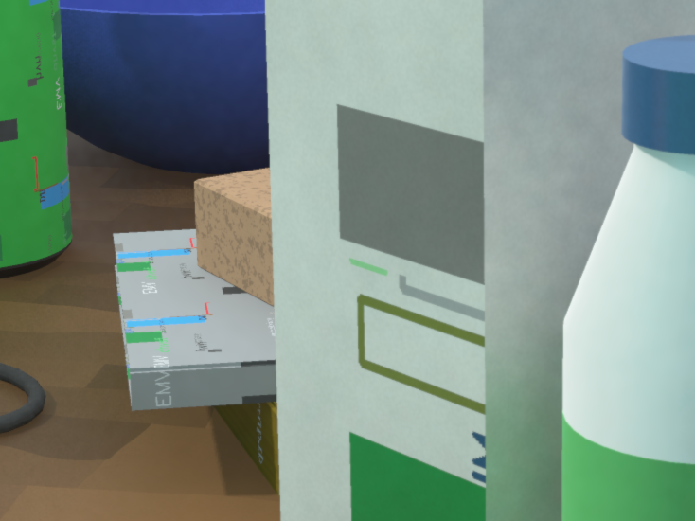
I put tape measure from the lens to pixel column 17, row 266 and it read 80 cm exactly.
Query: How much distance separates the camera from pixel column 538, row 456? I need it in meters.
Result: The depth is 0.446 m.
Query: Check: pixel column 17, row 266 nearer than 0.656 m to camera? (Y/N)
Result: N
